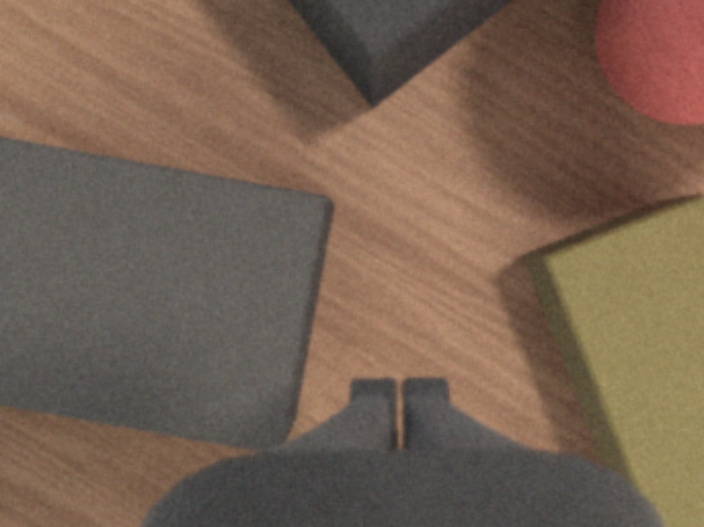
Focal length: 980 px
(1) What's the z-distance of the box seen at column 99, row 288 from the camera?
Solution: 21.5 centimetres
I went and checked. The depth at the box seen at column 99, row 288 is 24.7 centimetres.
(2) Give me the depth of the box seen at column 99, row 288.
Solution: 24.7 centimetres
